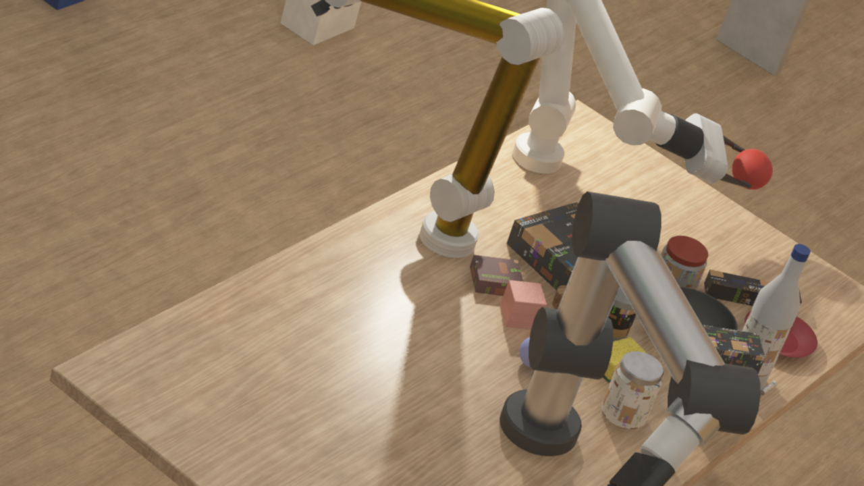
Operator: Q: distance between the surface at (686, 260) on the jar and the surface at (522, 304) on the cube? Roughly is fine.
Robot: ~0.4 m
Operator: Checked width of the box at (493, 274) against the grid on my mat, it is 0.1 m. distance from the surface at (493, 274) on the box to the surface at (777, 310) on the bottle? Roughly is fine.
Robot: ~0.5 m
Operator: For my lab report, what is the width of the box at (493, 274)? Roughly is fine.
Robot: 0.1 m
